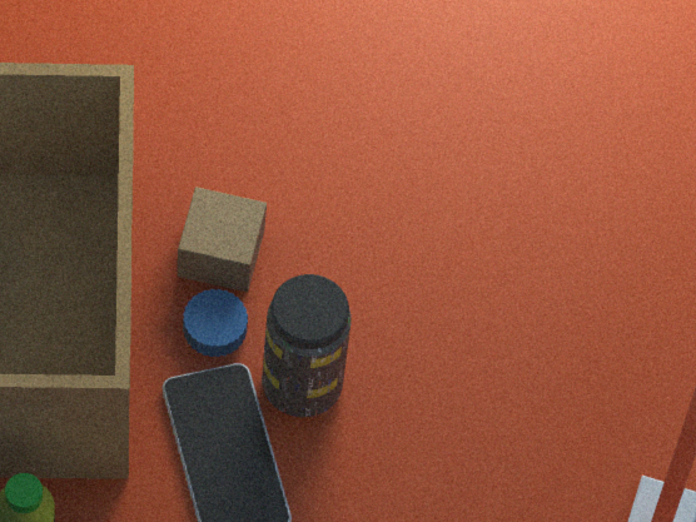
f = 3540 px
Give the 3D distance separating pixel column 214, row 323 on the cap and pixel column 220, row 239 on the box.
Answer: about 7 cm
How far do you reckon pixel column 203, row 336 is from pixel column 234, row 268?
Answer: about 6 cm
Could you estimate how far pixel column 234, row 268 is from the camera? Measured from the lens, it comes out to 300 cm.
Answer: 300 cm
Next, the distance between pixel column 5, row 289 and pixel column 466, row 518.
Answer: about 44 cm
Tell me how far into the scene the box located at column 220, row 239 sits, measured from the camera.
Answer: about 300 cm
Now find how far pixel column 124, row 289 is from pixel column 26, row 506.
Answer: about 19 cm
